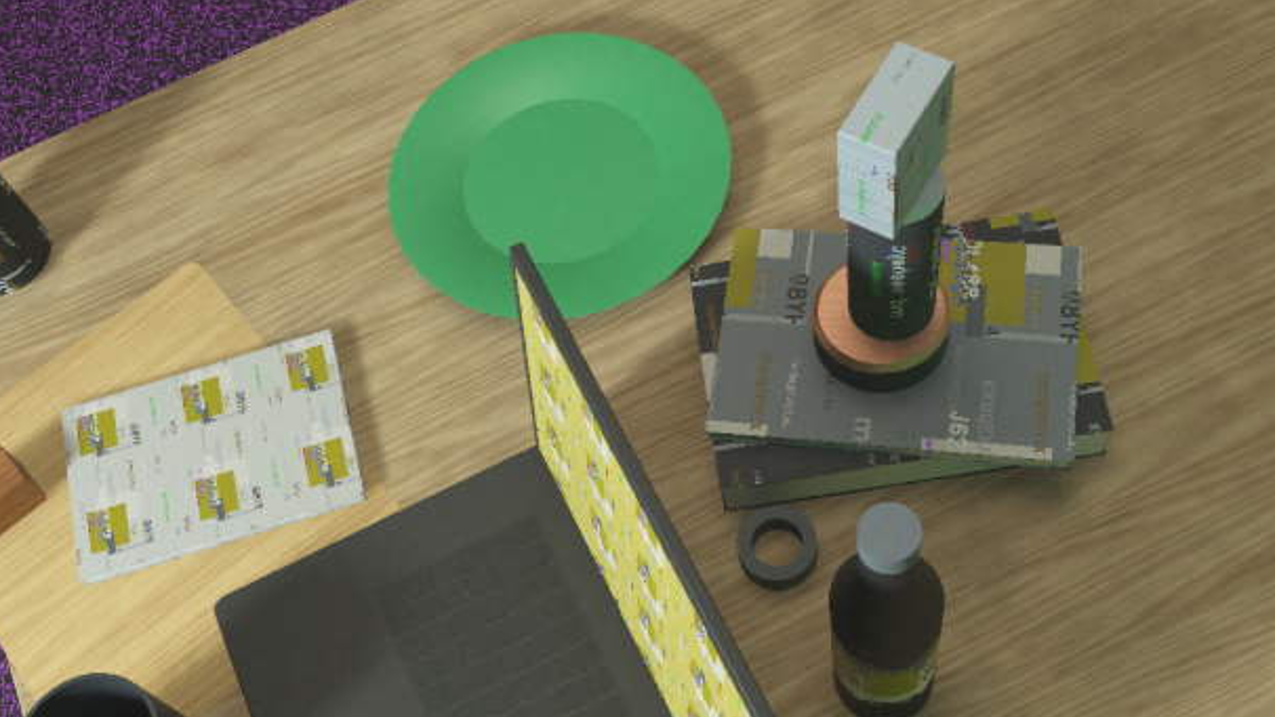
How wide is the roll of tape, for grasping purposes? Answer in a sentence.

For the roll of tape, the width is 49 mm.

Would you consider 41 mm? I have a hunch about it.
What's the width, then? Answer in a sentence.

The roll of tape has a width of 49 mm.

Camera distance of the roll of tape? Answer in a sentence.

Seen from the camera, the roll of tape lies at a depth of 946 mm.

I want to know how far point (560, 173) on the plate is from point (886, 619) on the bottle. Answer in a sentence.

The straight-line distance between point (560, 173) on the plate and point (886, 619) on the bottle is 482 mm.

